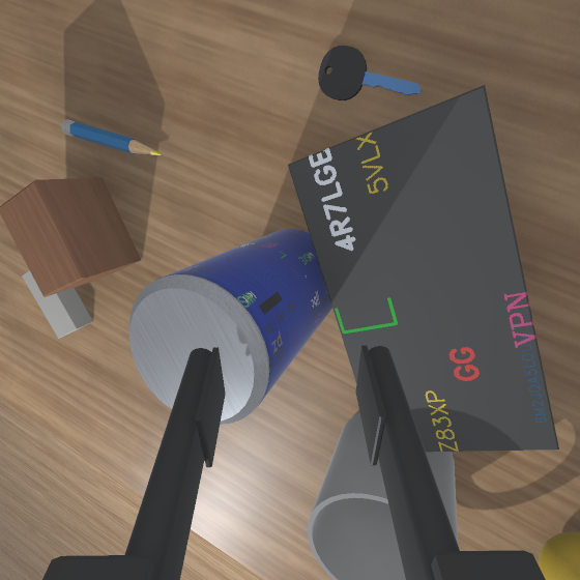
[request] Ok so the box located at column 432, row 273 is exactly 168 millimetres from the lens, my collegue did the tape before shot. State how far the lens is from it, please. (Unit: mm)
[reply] 168 millimetres
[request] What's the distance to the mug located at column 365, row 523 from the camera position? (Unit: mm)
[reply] 256 millimetres
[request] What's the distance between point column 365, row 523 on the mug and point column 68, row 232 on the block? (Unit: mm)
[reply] 286 millimetres
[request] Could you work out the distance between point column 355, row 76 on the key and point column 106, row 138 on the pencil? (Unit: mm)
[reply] 179 millimetres
